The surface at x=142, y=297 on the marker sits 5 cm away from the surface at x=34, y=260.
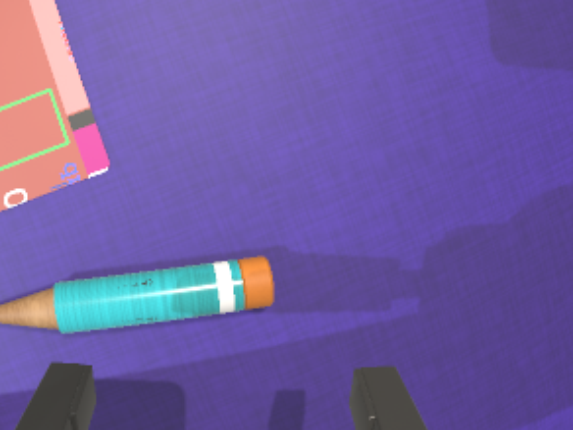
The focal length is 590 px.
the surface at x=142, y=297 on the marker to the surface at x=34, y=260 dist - 5 cm
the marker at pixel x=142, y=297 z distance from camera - 21.2 cm
